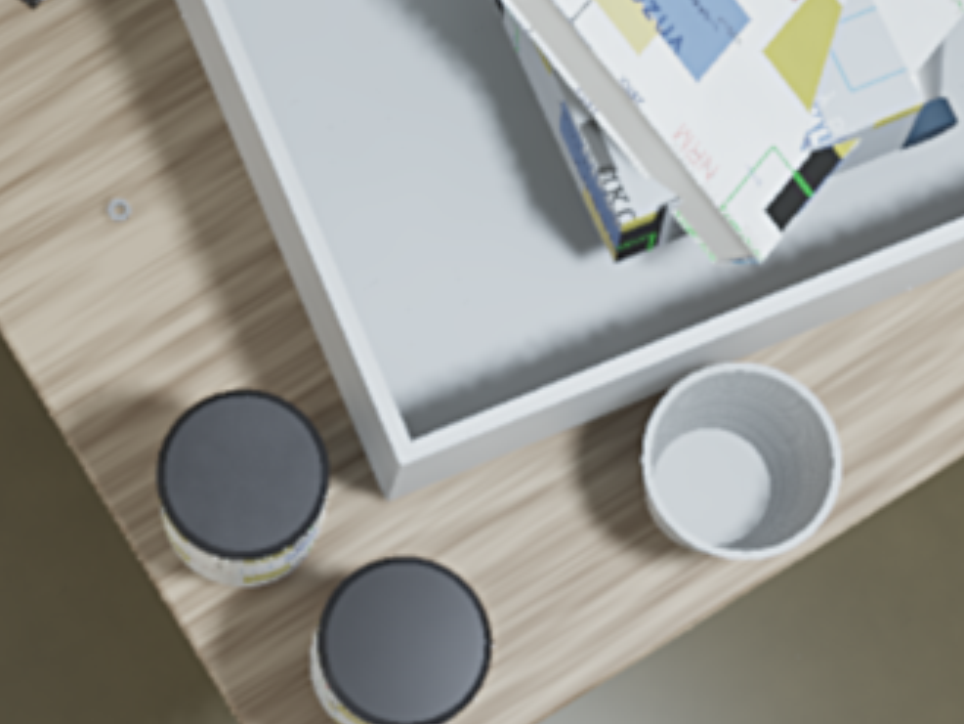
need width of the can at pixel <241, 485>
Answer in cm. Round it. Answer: 7
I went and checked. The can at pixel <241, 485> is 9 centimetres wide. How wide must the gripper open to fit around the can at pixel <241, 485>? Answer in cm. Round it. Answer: 9
